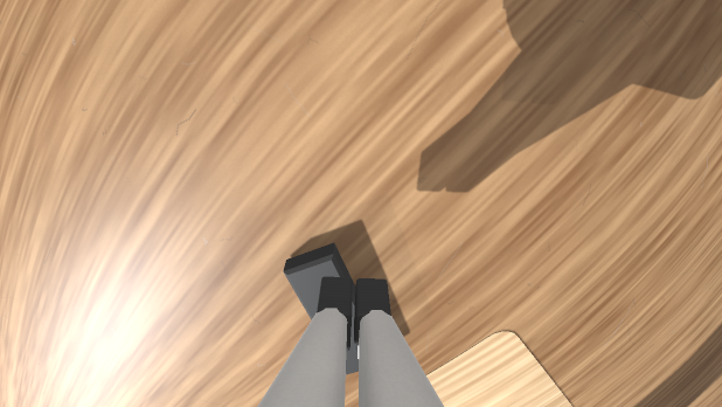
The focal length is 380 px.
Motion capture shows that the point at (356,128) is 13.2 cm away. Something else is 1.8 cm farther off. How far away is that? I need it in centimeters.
15 cm
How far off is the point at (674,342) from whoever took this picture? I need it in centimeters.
18.9 cm
